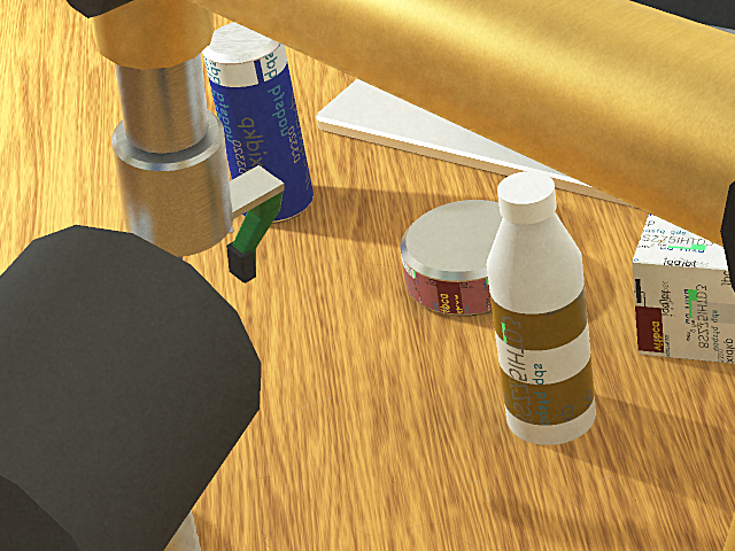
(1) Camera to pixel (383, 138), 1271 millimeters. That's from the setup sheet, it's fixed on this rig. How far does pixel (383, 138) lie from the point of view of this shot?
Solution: 1271 millimeters
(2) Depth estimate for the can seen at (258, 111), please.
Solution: 1161 millimeters
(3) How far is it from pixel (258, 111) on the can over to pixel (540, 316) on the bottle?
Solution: 300 millimeters
